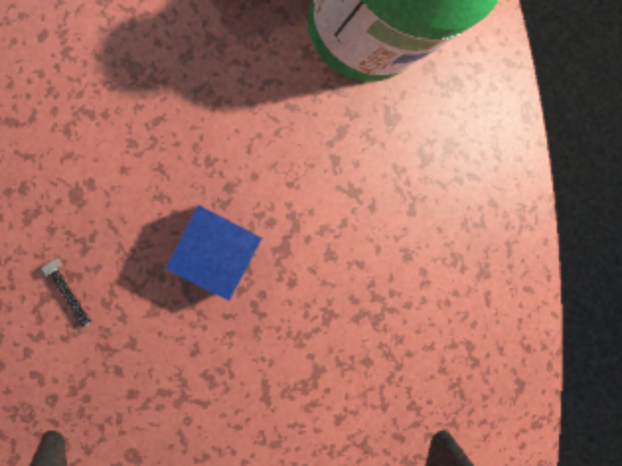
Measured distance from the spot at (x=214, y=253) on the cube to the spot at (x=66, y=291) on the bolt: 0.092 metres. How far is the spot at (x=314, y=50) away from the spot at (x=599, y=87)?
I get 1.681 metres.
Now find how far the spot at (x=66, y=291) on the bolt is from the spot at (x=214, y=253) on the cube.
You said it's 0.092 metres.
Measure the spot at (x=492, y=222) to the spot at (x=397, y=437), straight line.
Straight line: 0.151 metres.
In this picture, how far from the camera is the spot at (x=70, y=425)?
Depth: 0.302 metres.
